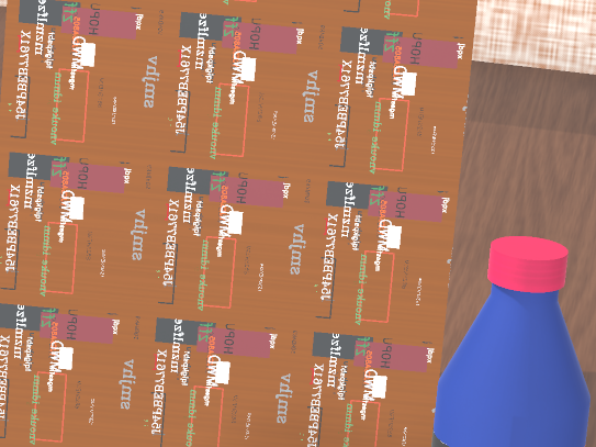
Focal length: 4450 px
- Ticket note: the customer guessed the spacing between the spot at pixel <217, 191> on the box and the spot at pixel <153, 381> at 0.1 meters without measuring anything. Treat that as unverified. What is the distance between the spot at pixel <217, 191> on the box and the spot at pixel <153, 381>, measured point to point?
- 0.09 meters.
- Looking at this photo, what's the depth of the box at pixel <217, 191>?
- 1.81 meters.
